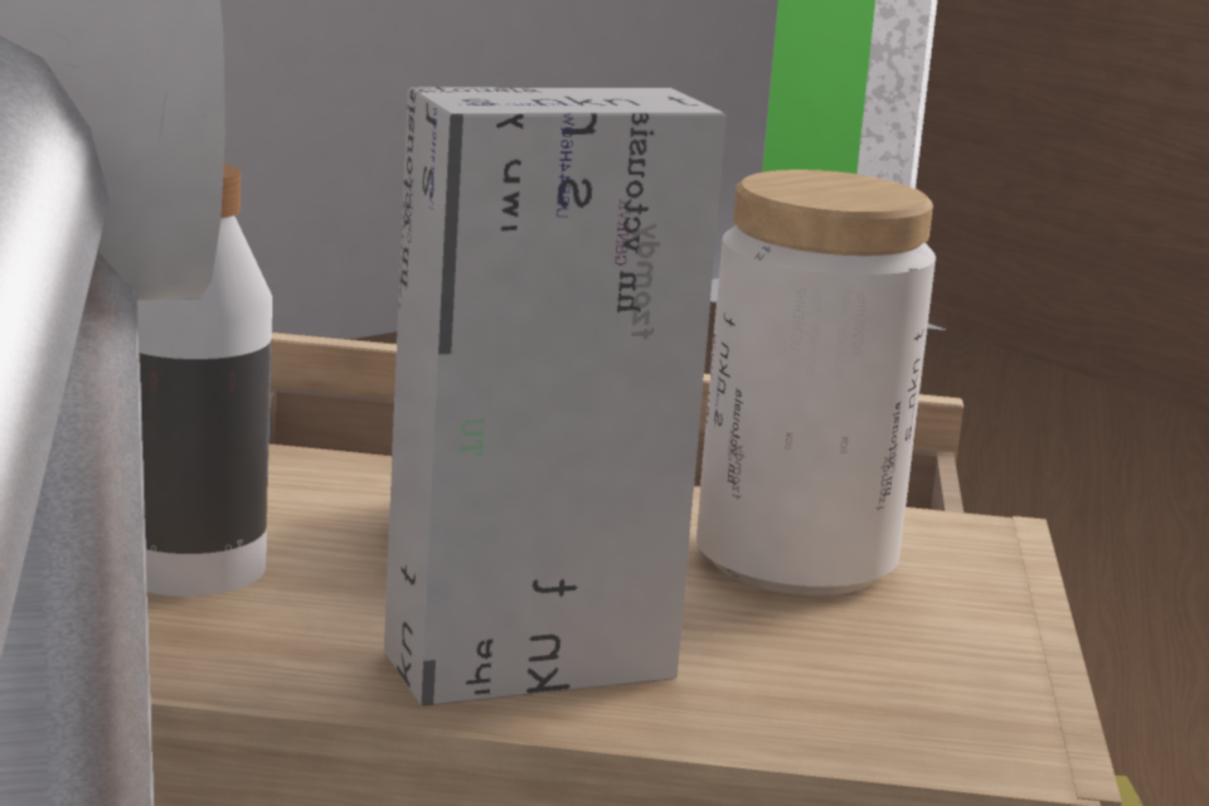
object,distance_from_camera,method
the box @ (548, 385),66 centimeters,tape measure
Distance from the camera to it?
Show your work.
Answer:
Depth = 66.0 cm (your figure)
There's nothing to calculate: the depth is 66.0 cm.
